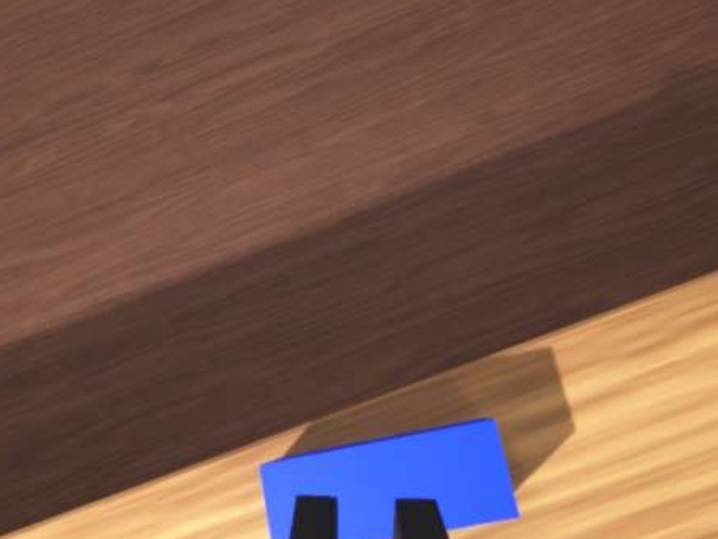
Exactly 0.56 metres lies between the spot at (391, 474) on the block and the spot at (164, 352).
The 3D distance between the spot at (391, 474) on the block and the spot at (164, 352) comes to 0.56 metres.
